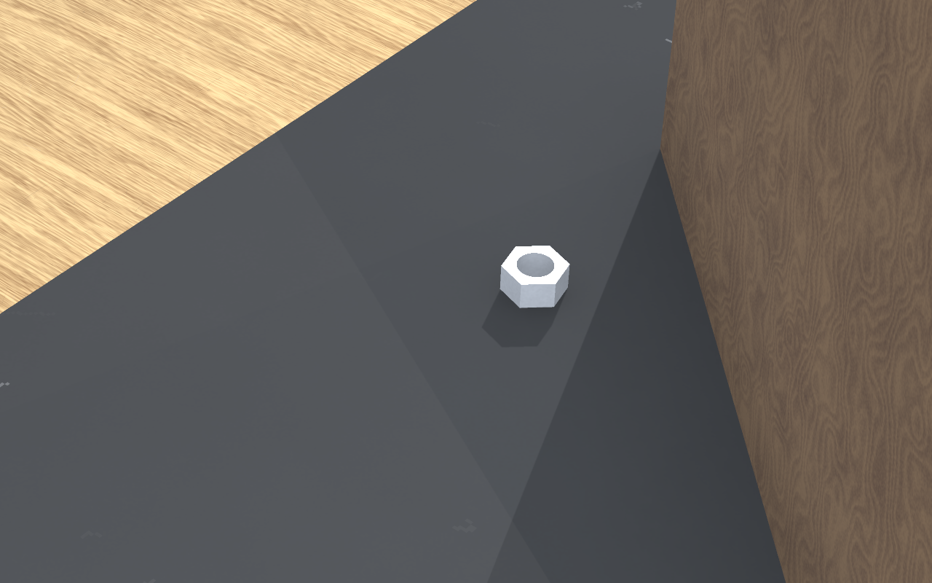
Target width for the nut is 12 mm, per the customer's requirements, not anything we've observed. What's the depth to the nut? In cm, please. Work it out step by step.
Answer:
Physical span ~ 1.4 cm
Edges: (501, 276), (568, 276)
Span in pixels = 568 - 501 = 67 px
Focal length ~ 2060 px
Distance = focal length * physical span / span in pixels = 2060 * 1.4 / 67 = 43.0 cm
